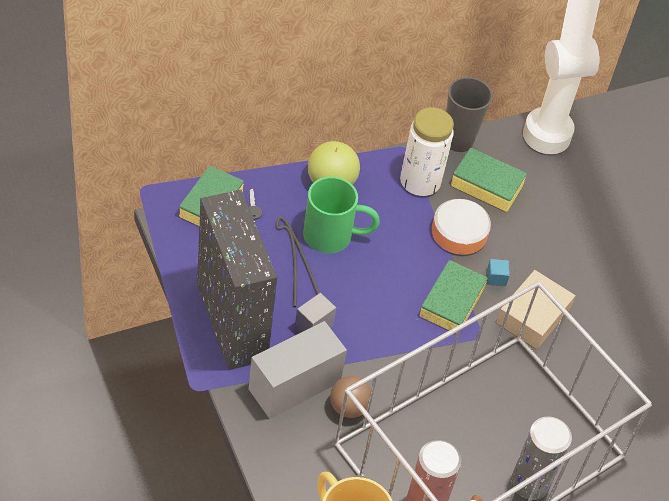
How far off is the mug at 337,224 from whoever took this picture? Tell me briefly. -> Around 210 centimeters.
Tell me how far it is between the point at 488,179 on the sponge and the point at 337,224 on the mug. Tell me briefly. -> Roughly 27 centimeters.
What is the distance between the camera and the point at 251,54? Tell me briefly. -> Around 246 centimeters.
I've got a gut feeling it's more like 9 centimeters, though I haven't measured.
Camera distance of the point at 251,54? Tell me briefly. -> 246 centimeters from the camera.
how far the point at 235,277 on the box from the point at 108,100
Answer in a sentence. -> My estimate is 66 centimeters.
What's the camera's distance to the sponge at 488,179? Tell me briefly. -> 223 centimeters, roughly.
